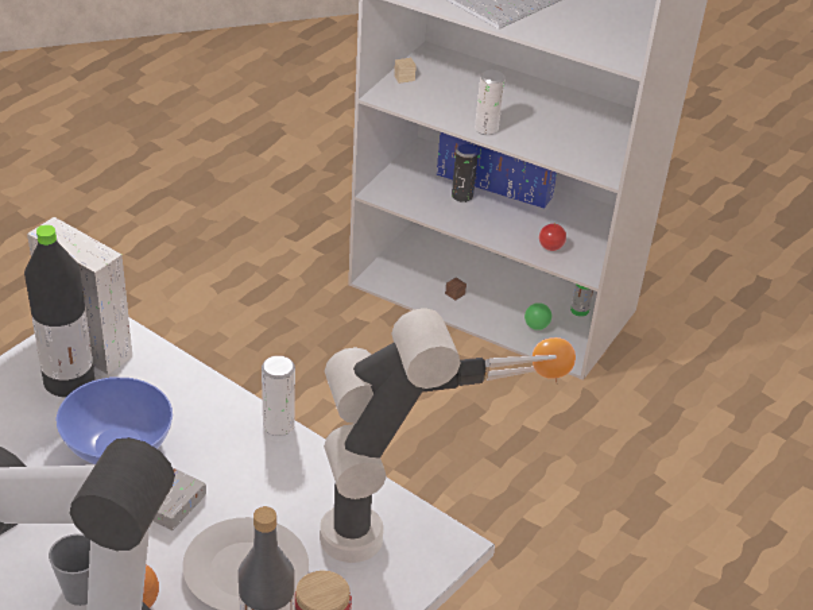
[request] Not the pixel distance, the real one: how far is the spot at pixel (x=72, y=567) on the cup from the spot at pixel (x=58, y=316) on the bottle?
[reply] about 1.4 ft
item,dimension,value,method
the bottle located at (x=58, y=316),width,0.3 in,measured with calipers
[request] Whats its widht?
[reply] Roughly 0.3 ft. The 0.3 in figure must have the wrong number or unit.
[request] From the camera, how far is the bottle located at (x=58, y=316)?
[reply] about 7.5 ft
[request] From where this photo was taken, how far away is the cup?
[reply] about 7 ft
